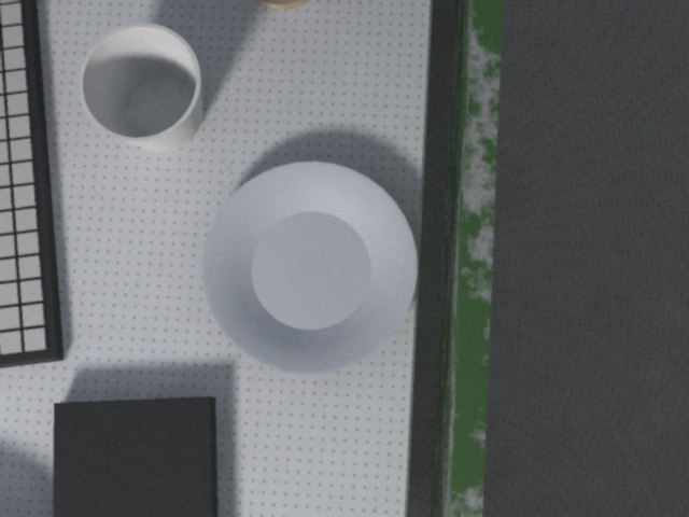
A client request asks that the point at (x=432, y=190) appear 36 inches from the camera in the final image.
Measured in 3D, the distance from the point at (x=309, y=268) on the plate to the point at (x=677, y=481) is 33 inches.
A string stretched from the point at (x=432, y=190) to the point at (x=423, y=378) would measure 10 inches.
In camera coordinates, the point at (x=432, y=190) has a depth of 64 inches.
